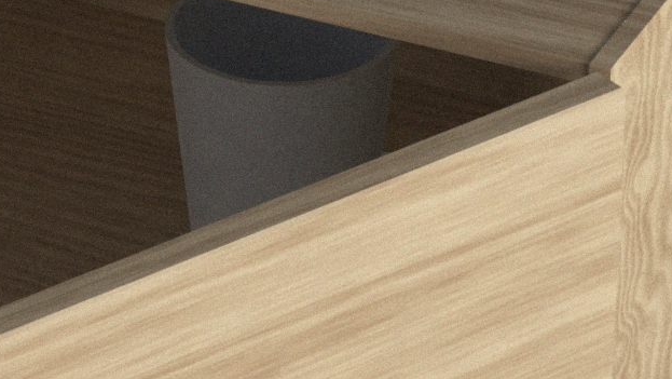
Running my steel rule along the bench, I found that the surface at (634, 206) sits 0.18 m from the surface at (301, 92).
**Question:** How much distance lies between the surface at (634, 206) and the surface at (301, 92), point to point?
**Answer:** 0.18 m.

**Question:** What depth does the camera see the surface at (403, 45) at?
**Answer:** 2.09 m.

